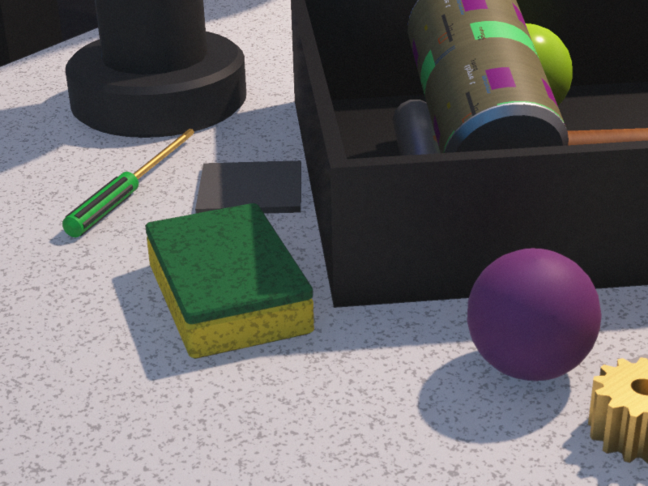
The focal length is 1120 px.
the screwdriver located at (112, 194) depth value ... 0.628 m
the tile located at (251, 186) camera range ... 0.647 m
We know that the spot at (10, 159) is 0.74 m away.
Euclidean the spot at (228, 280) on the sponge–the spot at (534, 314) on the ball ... 0.153 m
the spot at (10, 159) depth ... 0.74 m
